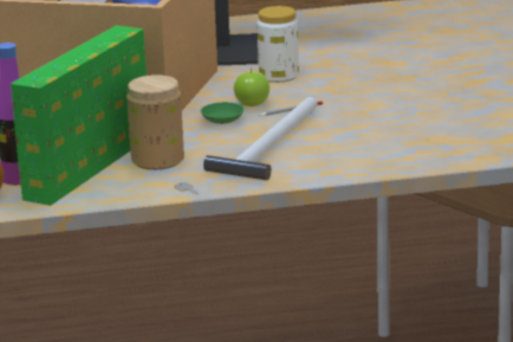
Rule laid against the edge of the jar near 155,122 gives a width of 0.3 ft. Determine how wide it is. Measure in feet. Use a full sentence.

The width of the jar near 155,122 is 0.3 ft.

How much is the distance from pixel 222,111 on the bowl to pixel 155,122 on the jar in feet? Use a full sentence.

Pixel 222,111 on the bowl and pixel 155,122 on the jar are 1 ft apart.

